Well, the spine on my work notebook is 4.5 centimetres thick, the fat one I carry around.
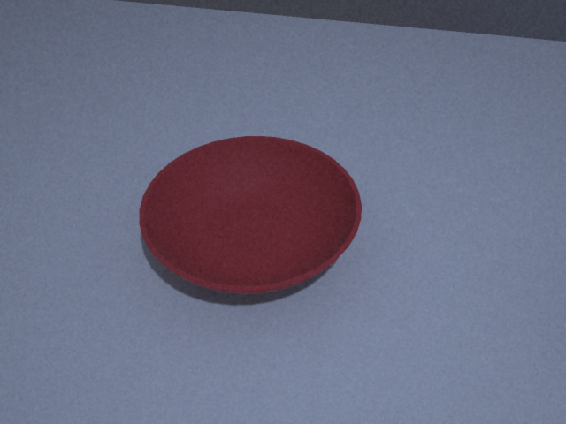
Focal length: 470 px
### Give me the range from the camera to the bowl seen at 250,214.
Looks like 30.7 centimetres.

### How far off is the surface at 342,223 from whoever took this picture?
It's 27.9 centimetres away.

